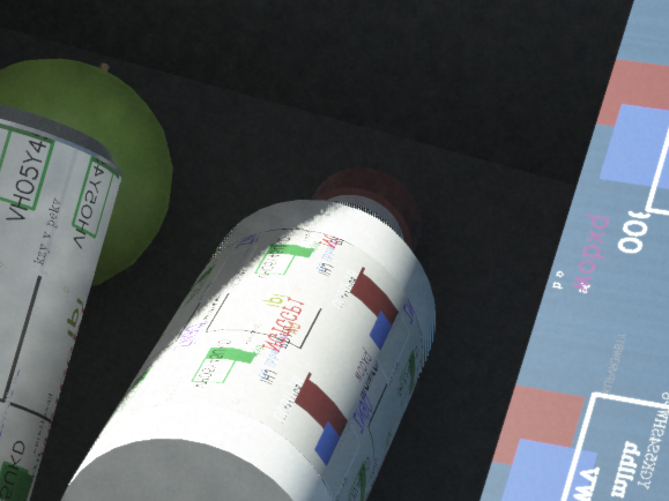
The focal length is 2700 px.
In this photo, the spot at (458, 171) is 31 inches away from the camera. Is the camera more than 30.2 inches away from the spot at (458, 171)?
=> Yes.
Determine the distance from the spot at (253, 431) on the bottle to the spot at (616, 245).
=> 4.5 inches
